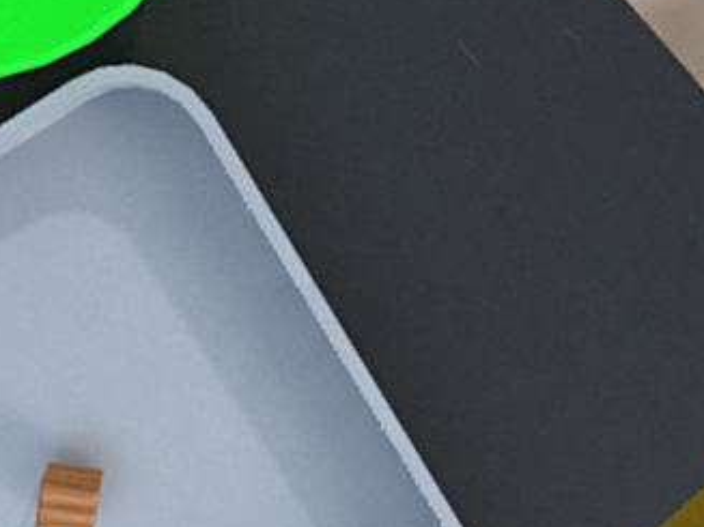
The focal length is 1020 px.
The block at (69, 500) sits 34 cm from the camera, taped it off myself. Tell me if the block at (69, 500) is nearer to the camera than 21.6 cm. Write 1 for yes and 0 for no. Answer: 0
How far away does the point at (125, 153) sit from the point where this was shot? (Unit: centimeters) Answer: About 35 cm
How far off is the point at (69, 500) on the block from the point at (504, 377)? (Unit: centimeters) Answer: About 16.5 cm
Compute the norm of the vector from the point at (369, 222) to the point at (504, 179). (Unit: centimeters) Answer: About 5 cm
